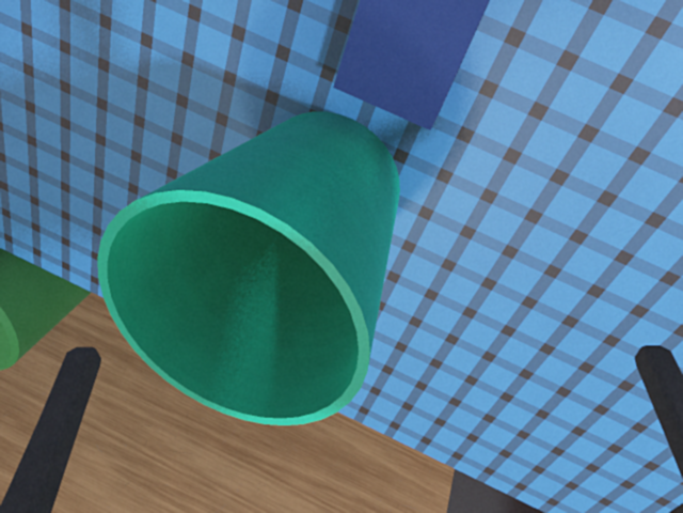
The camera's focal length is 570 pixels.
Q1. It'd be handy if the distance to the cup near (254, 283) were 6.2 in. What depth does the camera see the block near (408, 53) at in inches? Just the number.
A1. 6.7

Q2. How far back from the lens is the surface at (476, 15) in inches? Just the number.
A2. 6.2

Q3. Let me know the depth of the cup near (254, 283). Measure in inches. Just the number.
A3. 8.4

